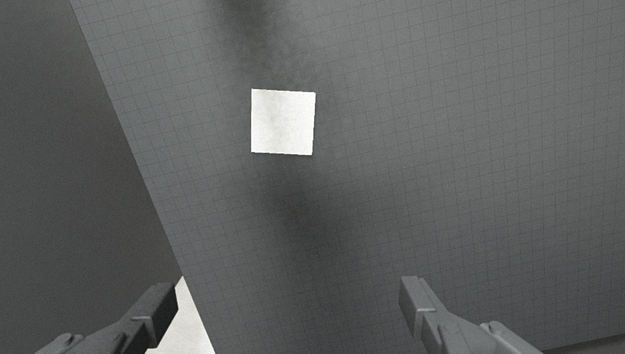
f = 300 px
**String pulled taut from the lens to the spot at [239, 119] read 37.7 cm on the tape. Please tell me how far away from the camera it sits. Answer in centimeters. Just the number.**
37.7

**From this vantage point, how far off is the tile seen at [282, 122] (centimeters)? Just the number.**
37.5

